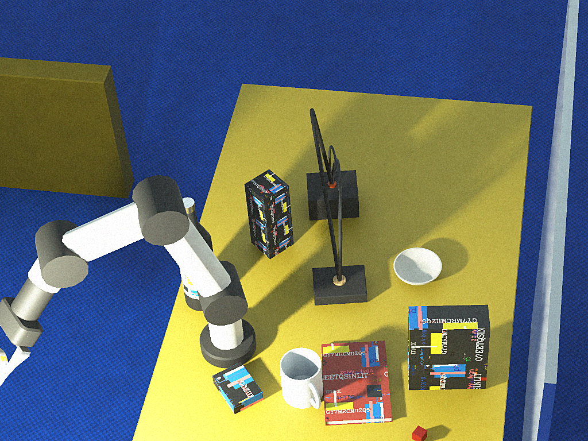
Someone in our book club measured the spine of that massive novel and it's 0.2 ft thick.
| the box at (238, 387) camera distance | 9 ft |
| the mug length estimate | 0.4 ft |
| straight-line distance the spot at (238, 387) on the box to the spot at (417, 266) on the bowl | 1.7 ft |
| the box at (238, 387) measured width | 0.2 ft |
